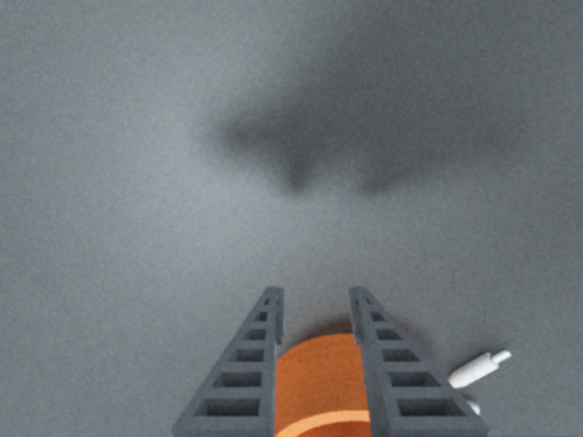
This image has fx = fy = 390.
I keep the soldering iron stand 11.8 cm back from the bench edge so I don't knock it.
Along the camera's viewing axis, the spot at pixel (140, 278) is 21.2 cm out.
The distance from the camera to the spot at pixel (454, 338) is 23.8 cm.
